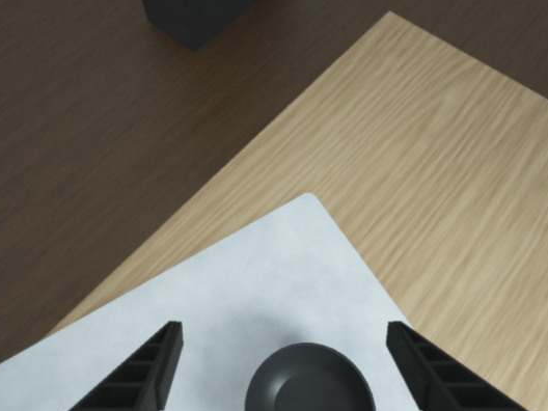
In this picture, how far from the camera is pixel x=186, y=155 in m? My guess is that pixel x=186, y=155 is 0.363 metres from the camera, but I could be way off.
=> Close to 1.473 metres.
